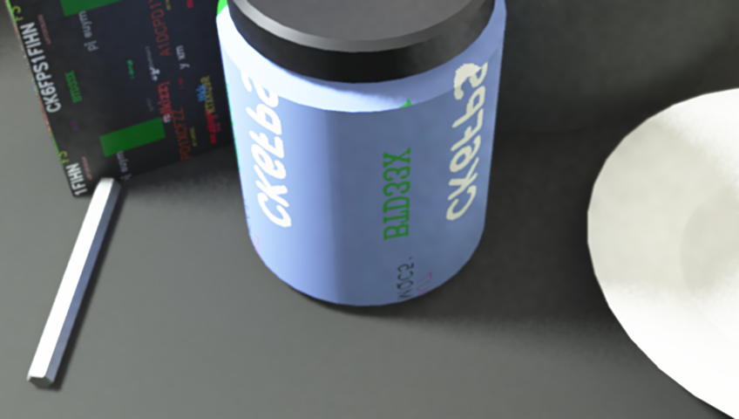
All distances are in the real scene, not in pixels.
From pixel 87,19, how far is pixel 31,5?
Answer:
0.018 m
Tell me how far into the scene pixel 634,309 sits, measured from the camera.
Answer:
0.353 m
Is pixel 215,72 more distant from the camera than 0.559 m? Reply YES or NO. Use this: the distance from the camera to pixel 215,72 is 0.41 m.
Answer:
NO
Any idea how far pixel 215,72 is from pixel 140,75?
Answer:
0.028 m
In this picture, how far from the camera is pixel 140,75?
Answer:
0.396 m
